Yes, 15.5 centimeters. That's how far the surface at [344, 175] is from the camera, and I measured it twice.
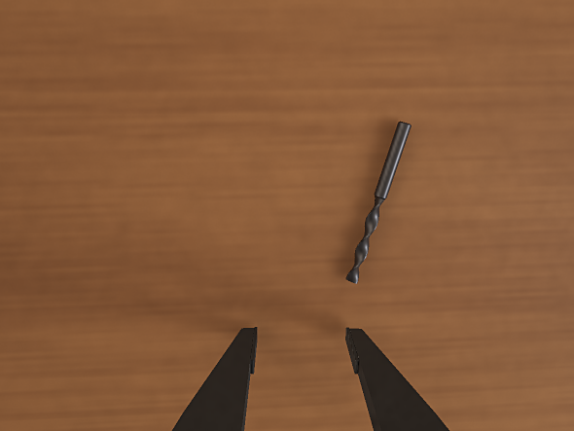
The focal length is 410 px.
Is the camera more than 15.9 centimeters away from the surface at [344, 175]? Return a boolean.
False
